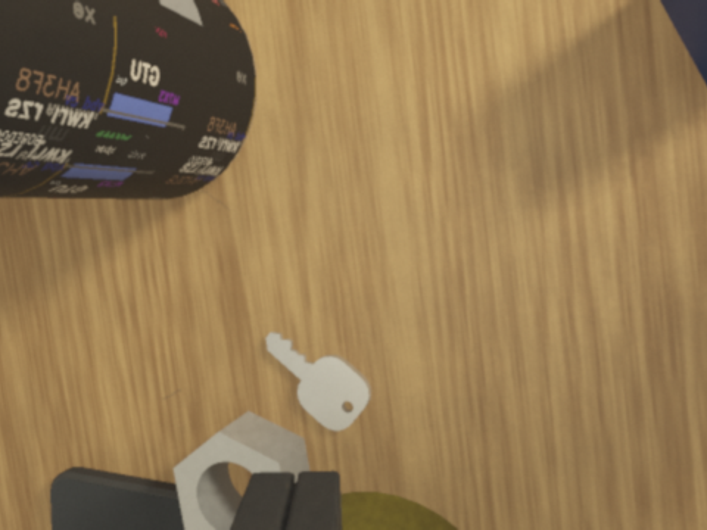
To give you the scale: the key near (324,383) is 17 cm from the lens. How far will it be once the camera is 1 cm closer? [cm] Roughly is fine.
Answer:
That would be 16 cm.
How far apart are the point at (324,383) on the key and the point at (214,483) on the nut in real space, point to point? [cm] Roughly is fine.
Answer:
I get 5 cm.
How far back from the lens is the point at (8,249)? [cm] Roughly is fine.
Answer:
20 cm from the camera.
